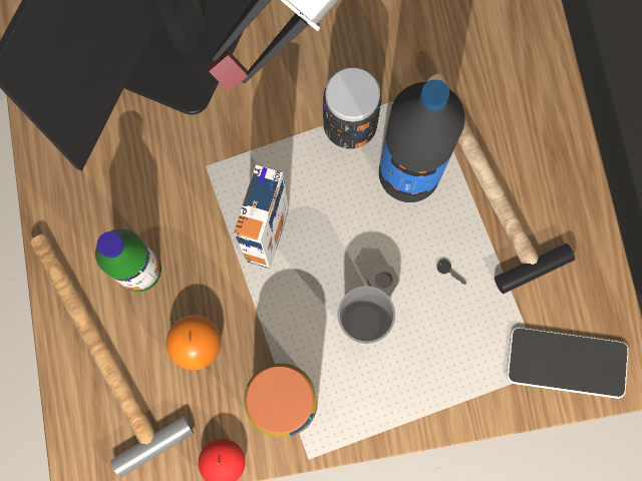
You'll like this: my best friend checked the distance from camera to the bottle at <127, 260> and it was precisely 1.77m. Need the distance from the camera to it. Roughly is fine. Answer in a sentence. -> That's given as 1.77m.
